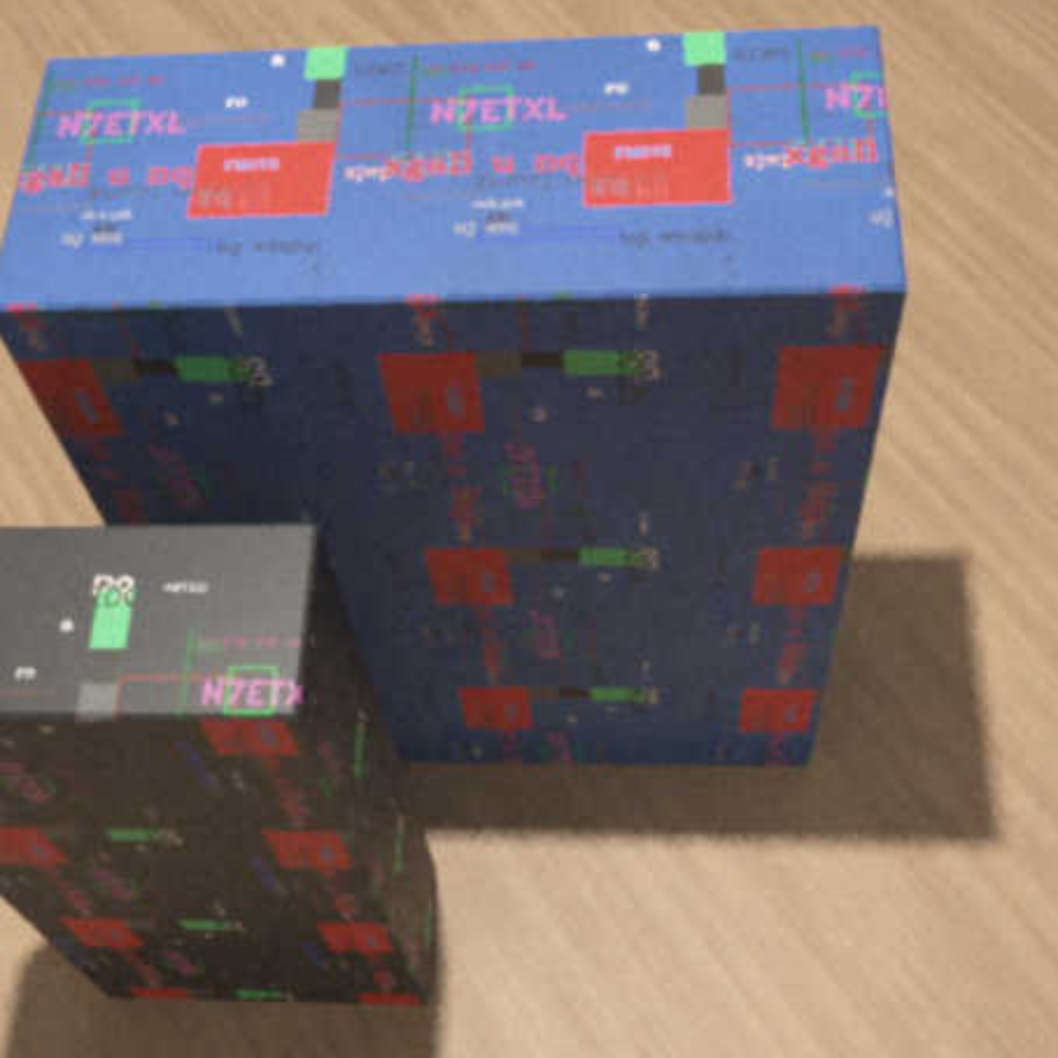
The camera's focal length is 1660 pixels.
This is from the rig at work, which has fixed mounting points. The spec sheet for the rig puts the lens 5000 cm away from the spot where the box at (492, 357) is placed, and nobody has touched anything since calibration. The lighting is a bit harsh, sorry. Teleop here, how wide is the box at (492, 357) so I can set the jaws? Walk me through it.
5000 cm can't be right, so I'll go by the picture.
Depth ≈ 30.3 cm
Opposite edges: (50, 427), (883, 393)
Size in pixels = √((883 - 50)² + (427 - 393)²) = 834 px
Real size = depth · size in pixels / focal length = 30.3 · 834 / 1660 = 15.2 cm
